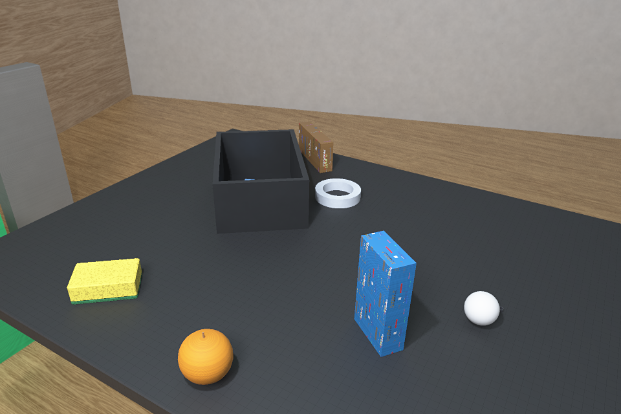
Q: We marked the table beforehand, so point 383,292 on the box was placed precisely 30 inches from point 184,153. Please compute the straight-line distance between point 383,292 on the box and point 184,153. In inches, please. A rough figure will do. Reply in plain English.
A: Straight line: 30 inches.
